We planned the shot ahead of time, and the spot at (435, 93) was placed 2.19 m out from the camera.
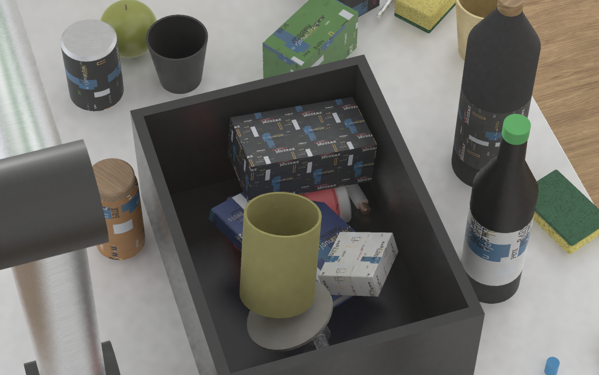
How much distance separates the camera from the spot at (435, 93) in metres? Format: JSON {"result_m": 2.19}
